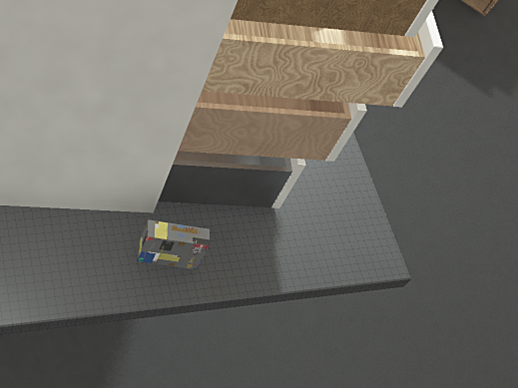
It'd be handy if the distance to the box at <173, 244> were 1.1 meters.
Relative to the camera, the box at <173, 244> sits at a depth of 1.3 meters.
